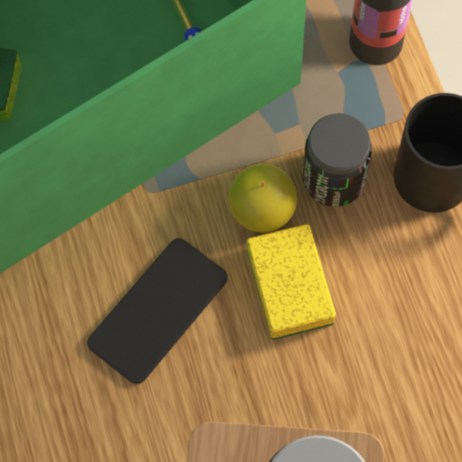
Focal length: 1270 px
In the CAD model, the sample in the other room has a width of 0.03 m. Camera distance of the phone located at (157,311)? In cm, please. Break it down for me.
Physical size ≈ 7.2 cm
Endpoints: (131, 288), (184, 332)
Size in pixels = √((184 - 131)² + (332 - 288)²) = 69 px
Depth = focal length × physical size / size in pixels = 1270 × 7.2 / 69 = 132.5 cm
